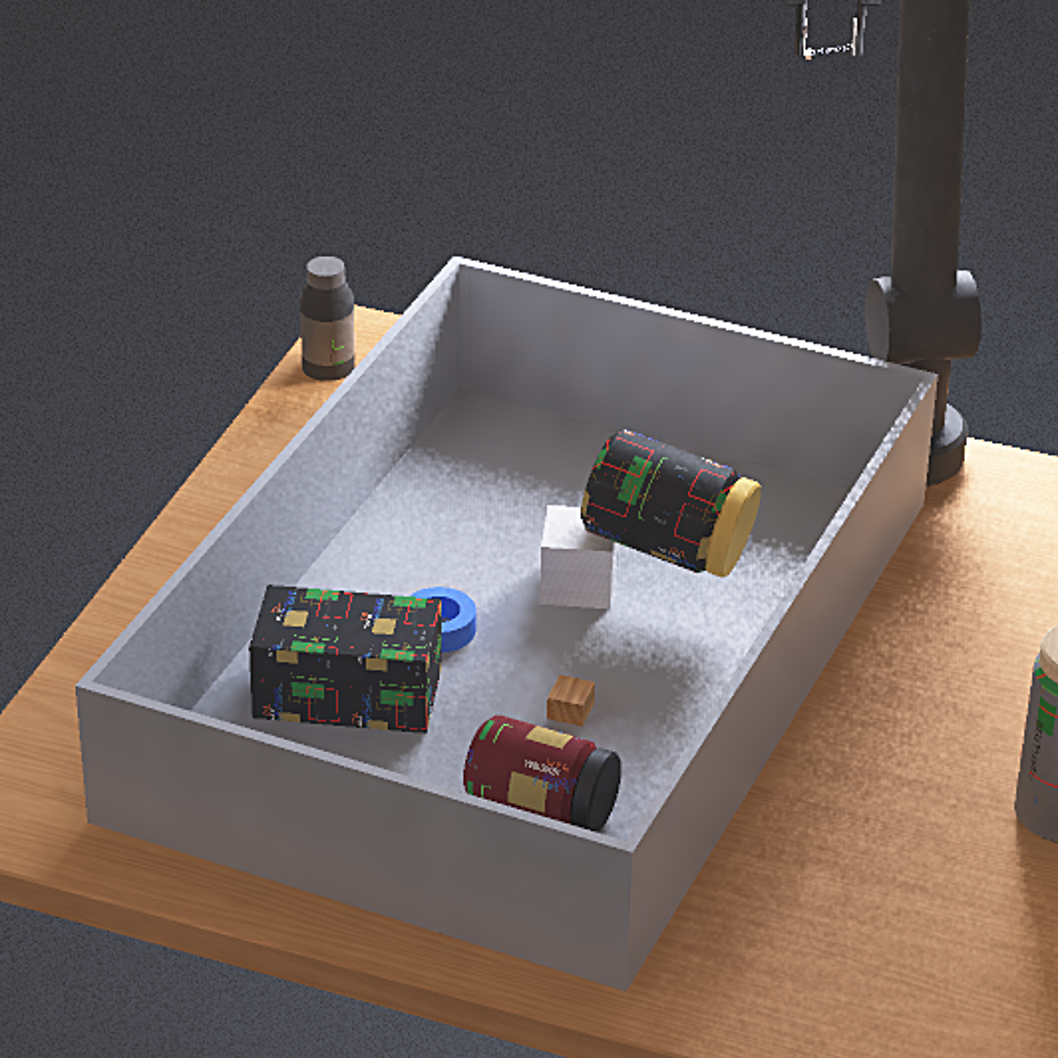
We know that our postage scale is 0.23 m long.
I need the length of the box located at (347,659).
0.13 m.

